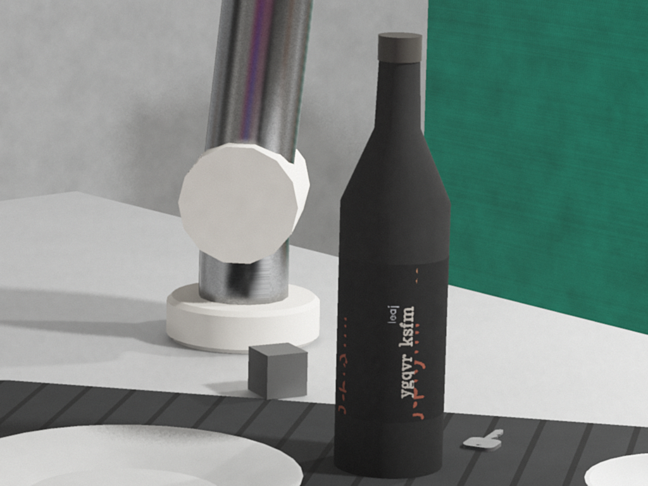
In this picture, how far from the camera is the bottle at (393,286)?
About 1.9 metres from the camera.

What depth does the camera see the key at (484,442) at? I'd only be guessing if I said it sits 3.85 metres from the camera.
Roughly 2.01 metres.

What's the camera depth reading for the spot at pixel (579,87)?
Estimated at 4.02 metres.

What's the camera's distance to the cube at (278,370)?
2.13 metres.

